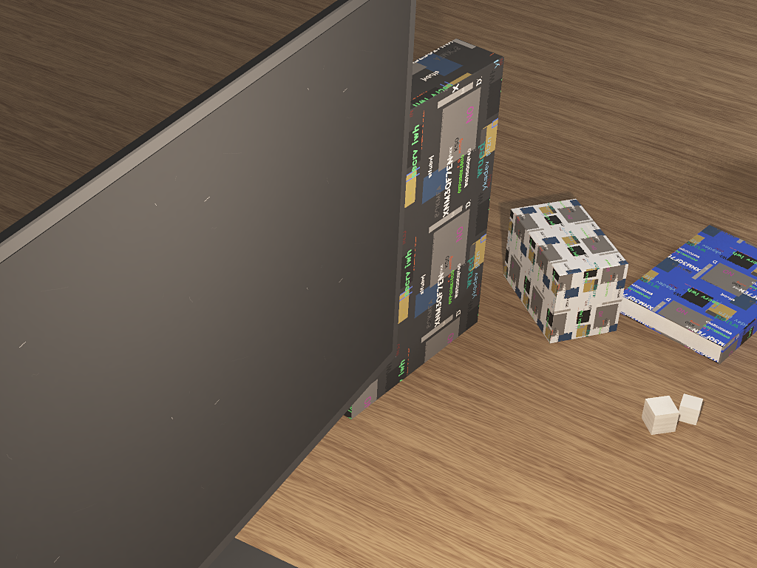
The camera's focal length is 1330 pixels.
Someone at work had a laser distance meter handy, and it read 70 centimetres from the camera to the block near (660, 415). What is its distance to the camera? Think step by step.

Distance = 70.0 cm (given)
So the depth is 70.0 cm.
